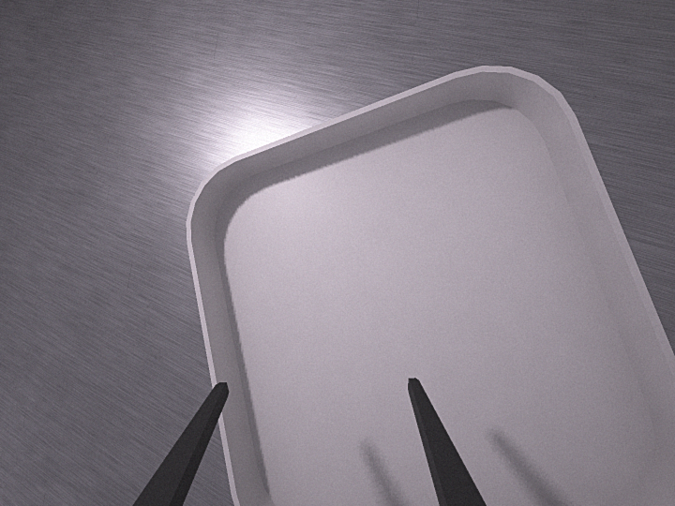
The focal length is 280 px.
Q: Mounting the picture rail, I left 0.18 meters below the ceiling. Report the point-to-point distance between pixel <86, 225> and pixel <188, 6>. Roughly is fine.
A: Around 0.2 meters, point to point.
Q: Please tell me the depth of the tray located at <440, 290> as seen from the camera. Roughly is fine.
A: Its depth is about 0.16 meters.
